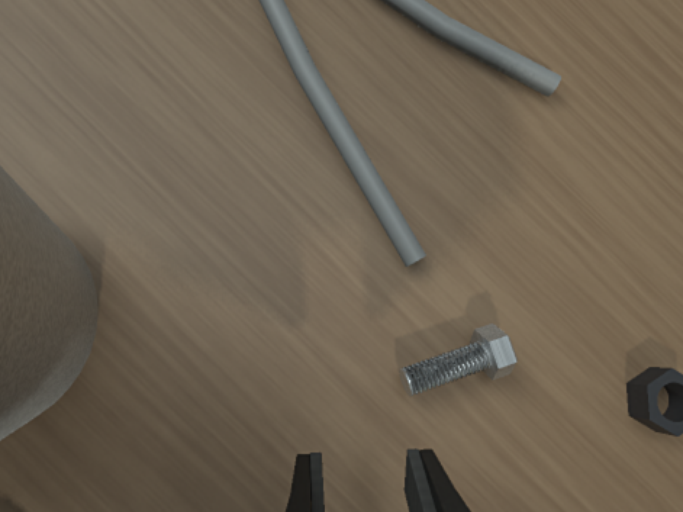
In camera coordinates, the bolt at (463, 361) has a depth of 13.2 cm.
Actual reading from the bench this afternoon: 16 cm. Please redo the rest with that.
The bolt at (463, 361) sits 16 cm from the camera.
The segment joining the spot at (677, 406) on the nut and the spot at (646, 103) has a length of 11.3 cm.
